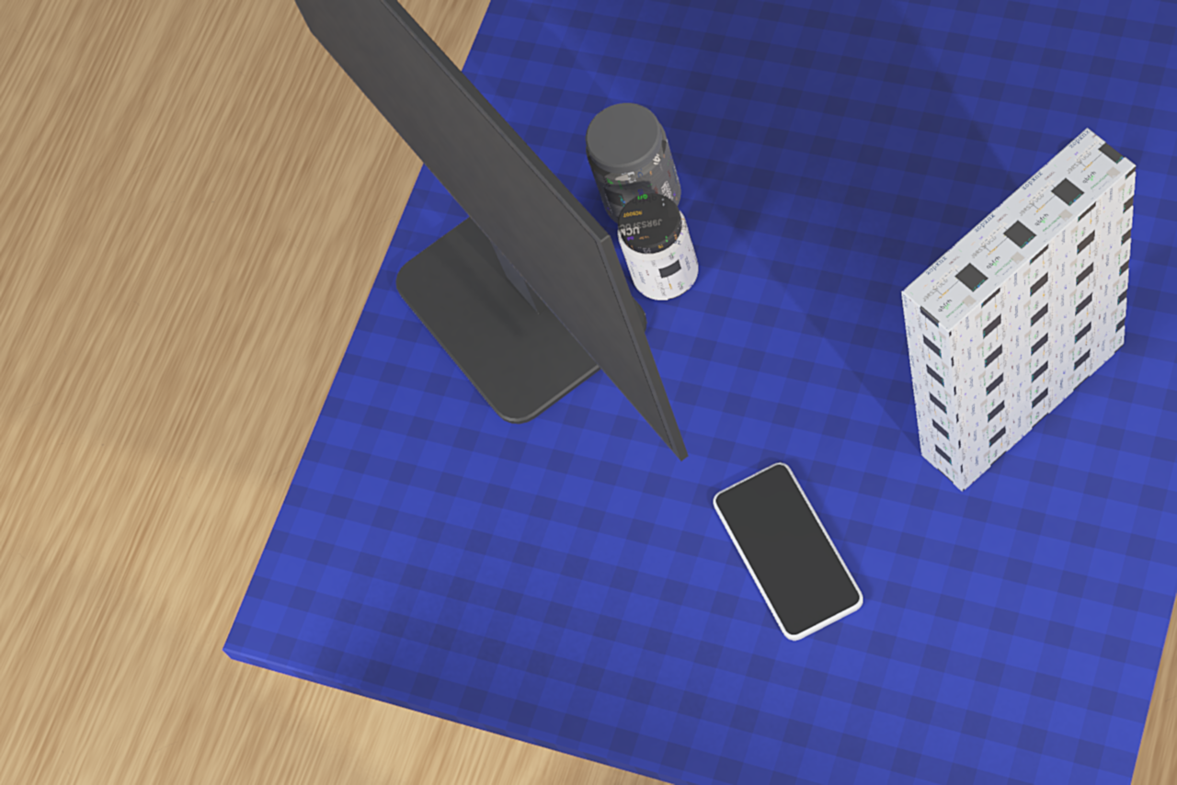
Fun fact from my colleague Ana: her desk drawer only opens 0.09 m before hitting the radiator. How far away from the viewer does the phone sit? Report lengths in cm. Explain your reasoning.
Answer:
Physical size ~ 15.6 cm
Endpoints: (748, 477), (828, 624)
Size in pixels = sqrt((828 - 748)**2 + (624 - 477)**2) = 167 px
Focal length ~ 2150 px
Distance = focal length * physical size / size in pixels = 2150 * 15.6 / 167 = 200.8 cm
